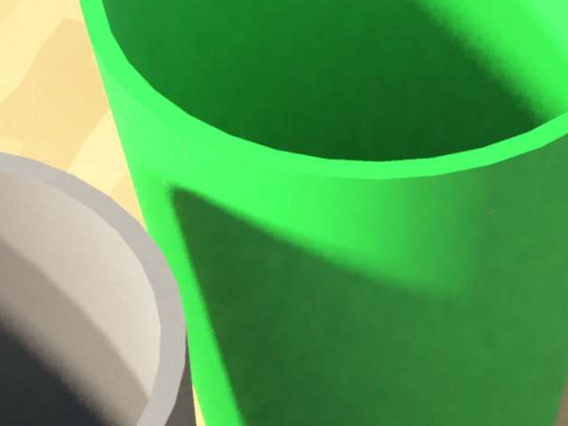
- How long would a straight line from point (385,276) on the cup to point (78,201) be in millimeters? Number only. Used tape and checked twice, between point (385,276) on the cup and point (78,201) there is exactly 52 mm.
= 52
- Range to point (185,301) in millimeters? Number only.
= 378
